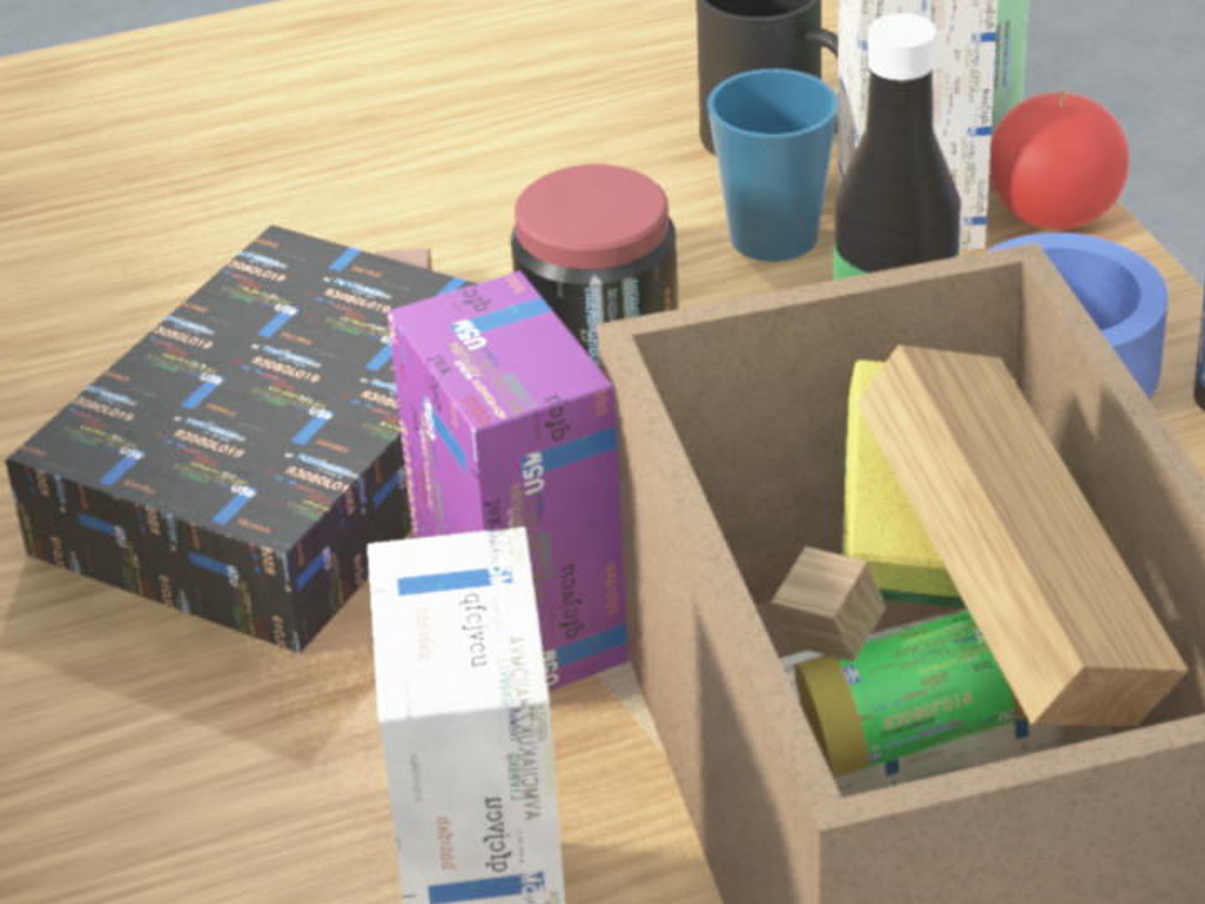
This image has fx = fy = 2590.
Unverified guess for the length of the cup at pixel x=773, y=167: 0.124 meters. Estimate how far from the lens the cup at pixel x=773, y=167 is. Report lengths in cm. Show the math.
Real span ≈ 10.6 cm
Opposite edges: (773, 69), (773, 261)
Span in pixels = 261 − 69 = 192 px
Distance = focal length × real span / span in pixels = 2590 × 10.6 / 192 = 143.0 cm
